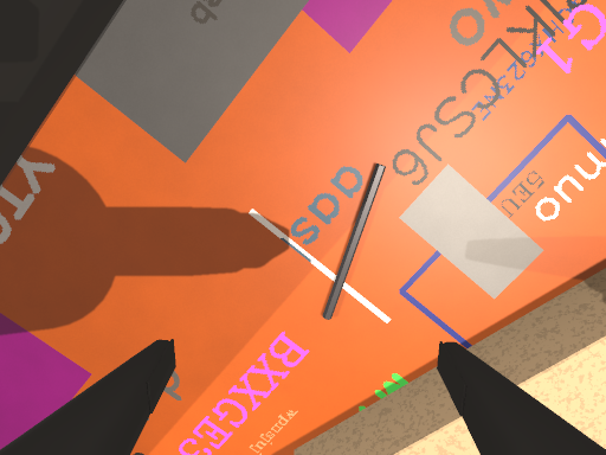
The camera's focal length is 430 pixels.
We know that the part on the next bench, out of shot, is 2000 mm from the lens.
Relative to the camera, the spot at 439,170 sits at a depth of 210 mm.
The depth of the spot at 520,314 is 229 mm.
